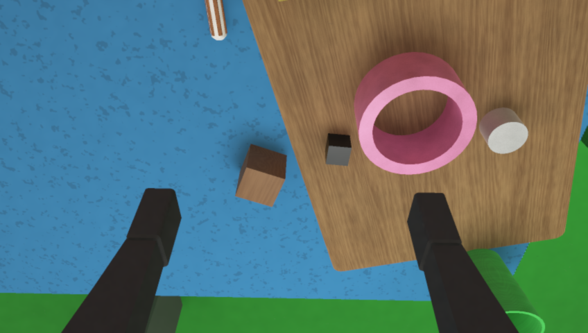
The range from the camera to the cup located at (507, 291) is 46.5 centimeters.
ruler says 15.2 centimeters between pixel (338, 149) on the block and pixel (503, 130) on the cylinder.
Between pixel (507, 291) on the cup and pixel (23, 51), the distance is 54.1 centimeters.
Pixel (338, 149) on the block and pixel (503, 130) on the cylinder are 15.2 centimeters apart.
